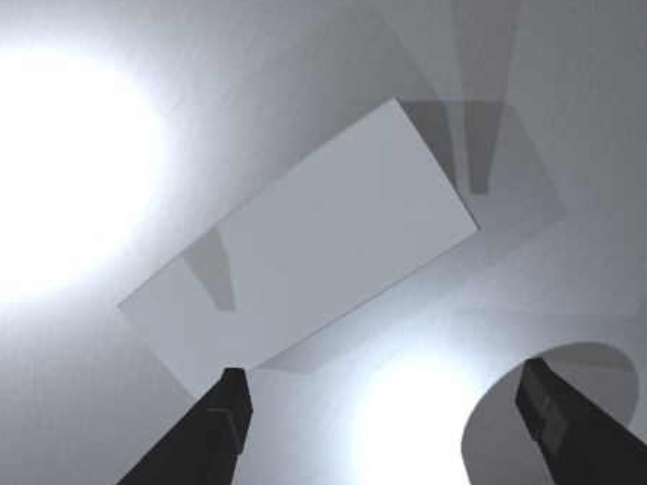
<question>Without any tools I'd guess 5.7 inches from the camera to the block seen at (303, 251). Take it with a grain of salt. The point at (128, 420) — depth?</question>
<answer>8 inches</answer>
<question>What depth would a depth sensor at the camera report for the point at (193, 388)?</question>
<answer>6 inches</answer>
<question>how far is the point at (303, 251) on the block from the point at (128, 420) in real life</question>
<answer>6.4 inches</answer>
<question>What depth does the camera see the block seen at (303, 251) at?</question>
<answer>5.2 inches</answer>
